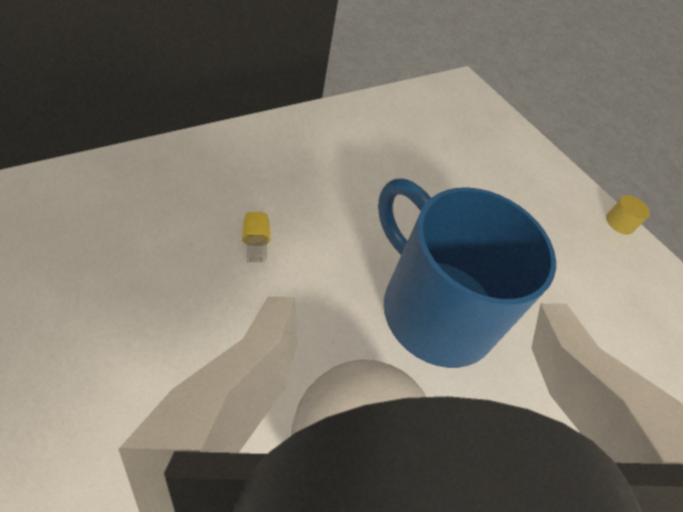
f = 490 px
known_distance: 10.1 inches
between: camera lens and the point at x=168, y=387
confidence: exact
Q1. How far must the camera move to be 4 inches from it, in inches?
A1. 6.1 inches

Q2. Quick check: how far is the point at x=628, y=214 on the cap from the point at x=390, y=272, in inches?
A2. roughly 8.2 inches

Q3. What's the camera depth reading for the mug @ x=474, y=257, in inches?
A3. roughly 12.4 inches

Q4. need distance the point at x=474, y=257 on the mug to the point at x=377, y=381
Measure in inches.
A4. roughly 5.5 inches

